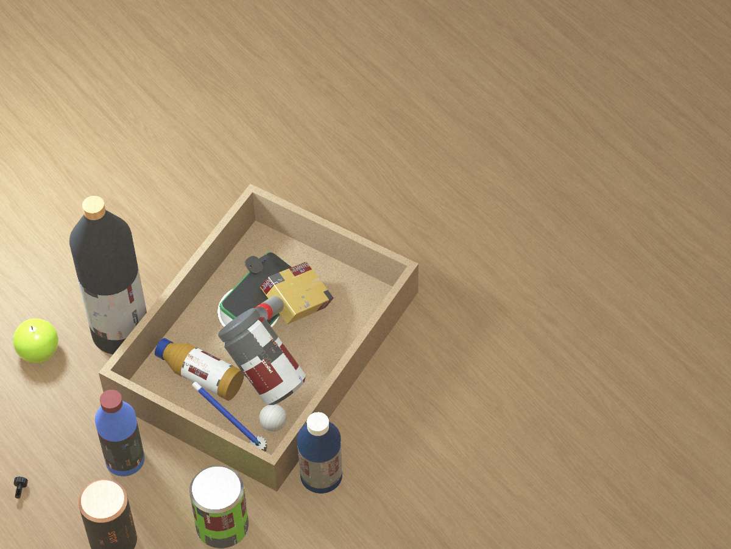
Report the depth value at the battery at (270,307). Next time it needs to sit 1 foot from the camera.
9 feet
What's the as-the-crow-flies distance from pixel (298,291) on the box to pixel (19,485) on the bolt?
1.6 feet
